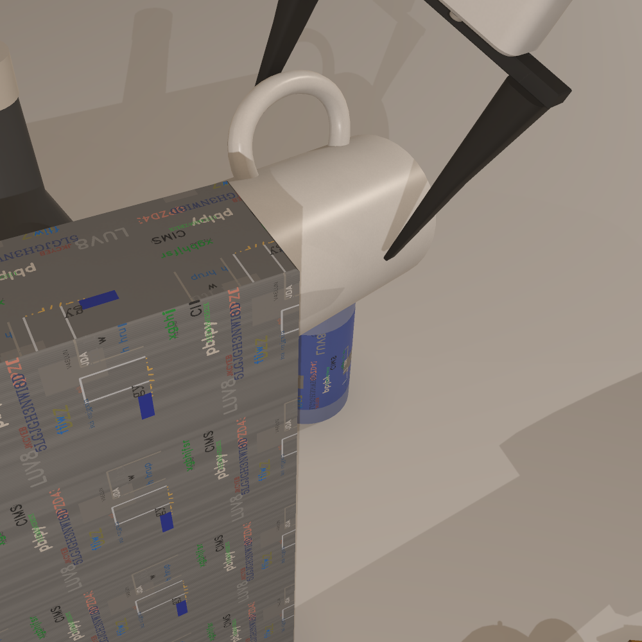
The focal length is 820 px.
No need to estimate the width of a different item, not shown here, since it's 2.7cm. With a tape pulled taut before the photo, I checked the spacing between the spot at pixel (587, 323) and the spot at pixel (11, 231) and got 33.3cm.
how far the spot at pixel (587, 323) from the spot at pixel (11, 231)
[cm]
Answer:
33.3cm
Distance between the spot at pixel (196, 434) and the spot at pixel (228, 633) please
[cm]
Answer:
roughly 9.9cm
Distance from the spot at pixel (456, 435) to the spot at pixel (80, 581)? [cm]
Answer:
roughly 24.2cm
